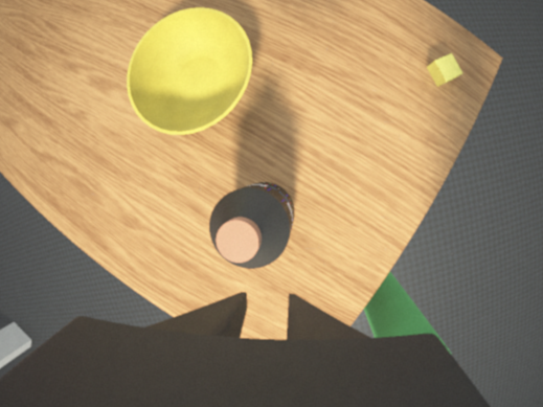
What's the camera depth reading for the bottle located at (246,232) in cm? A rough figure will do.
21 cm.
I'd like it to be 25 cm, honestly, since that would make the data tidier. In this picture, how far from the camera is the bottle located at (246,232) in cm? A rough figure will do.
21 cm.
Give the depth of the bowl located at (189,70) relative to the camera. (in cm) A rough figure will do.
33 cm.
